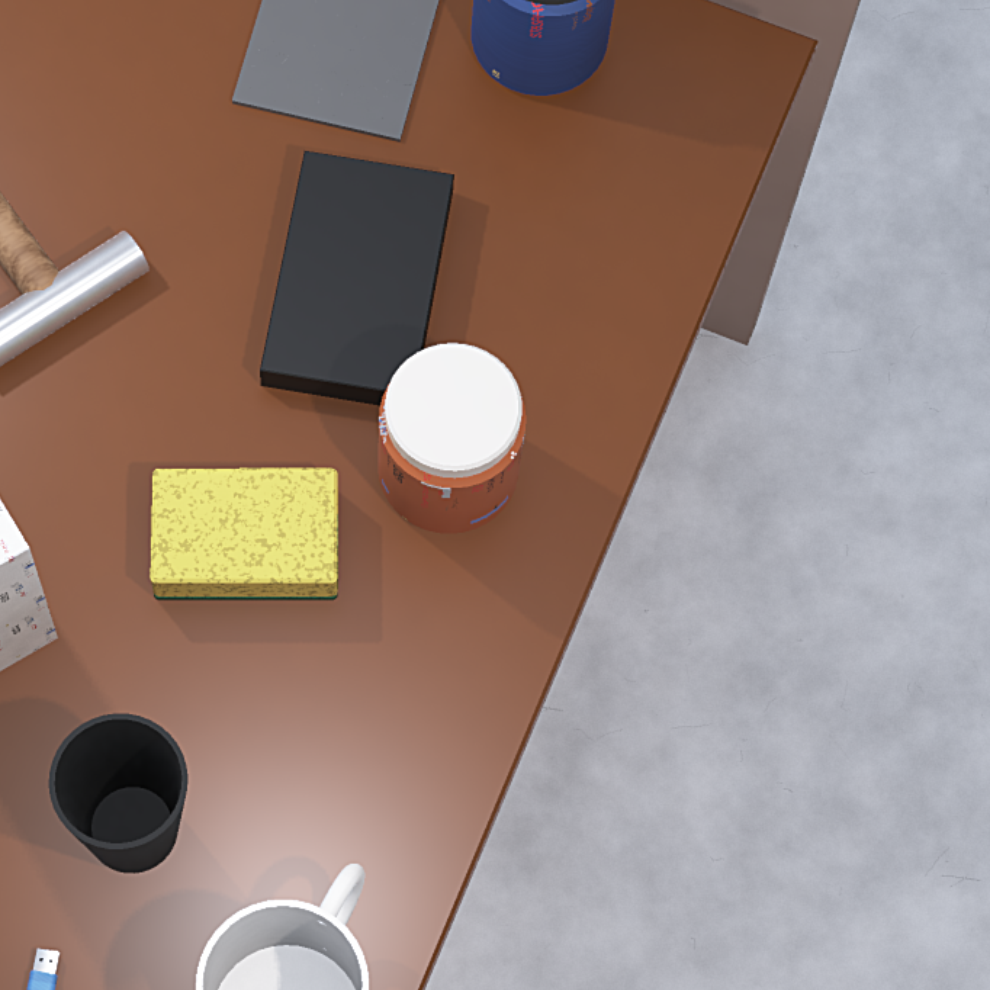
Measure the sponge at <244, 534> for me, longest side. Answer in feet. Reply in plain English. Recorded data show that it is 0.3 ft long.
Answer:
The true length of the sponge at <244, 534>, not its pixel size, is 0.3 ft.
